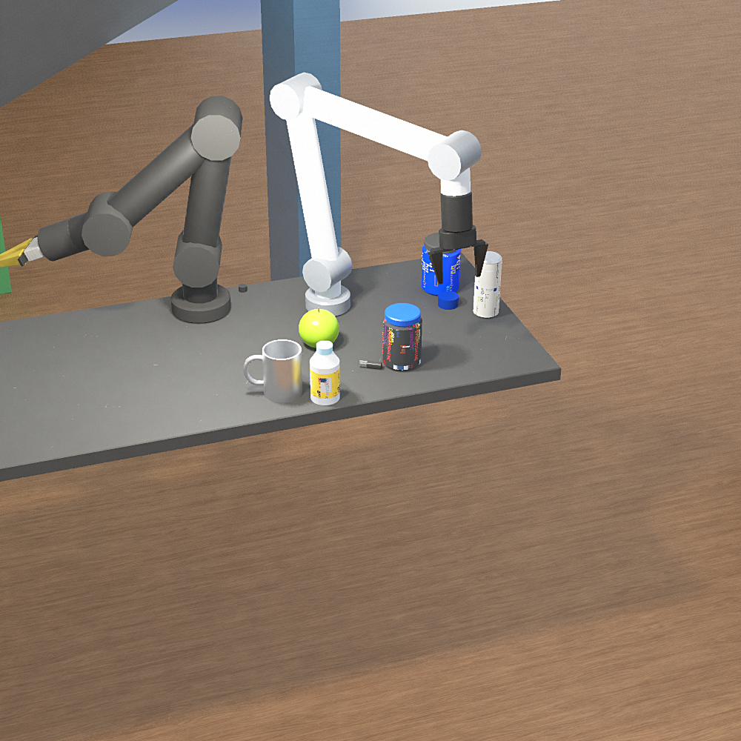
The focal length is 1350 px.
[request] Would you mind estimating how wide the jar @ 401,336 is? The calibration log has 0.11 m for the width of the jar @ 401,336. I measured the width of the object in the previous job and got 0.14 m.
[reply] 0.11 m
